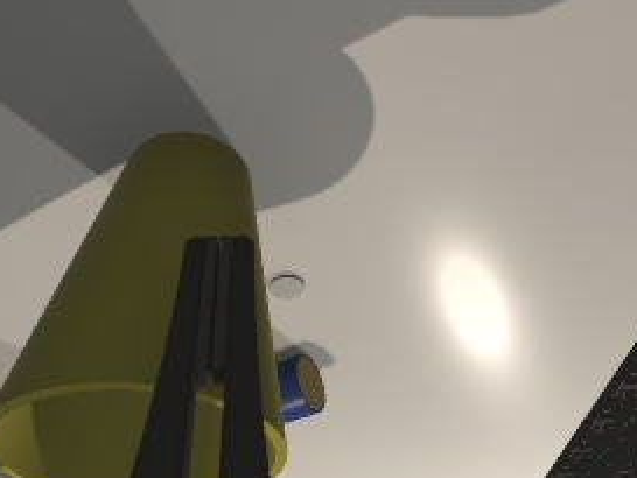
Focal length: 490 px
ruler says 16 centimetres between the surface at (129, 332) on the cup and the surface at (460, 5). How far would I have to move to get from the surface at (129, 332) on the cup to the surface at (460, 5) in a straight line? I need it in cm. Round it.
16
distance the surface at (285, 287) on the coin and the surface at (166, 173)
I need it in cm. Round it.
13
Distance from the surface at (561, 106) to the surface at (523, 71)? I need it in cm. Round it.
3
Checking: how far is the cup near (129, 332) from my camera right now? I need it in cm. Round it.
13
